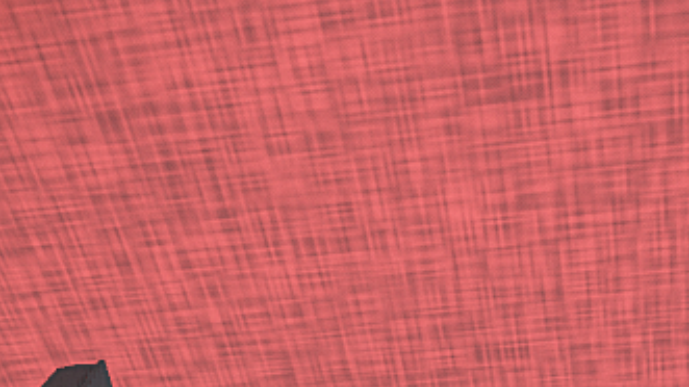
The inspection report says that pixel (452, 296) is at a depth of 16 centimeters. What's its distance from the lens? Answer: 16 centimeters
